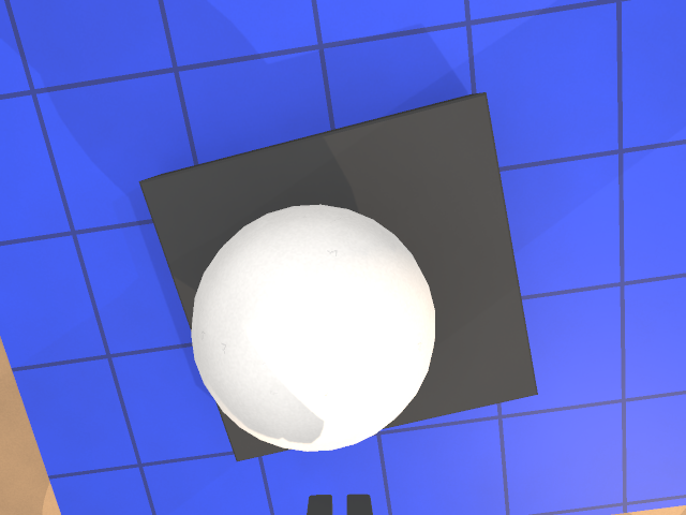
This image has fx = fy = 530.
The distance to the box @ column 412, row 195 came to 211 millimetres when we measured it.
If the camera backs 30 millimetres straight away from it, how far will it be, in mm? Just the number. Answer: 241
